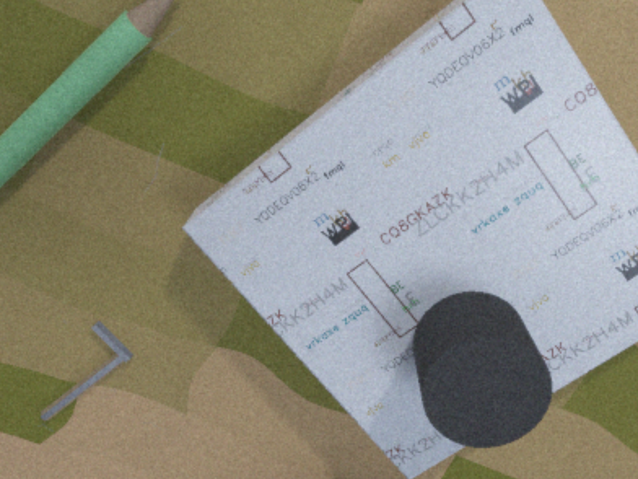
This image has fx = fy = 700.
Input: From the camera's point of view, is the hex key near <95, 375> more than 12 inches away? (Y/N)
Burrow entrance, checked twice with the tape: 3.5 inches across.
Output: N
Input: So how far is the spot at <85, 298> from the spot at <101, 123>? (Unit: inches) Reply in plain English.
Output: A string stretched from the spot at <85, 298> to the spot at <101, 123> would measure 2.5 inches.
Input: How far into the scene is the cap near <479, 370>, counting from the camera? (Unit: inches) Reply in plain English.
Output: The cap near <479, 370> has a depth from the camera of 7.6 inches.
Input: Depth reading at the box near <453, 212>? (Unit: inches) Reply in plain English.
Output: The distance from the camera to the box near <453, 212> is 8.3 inches.
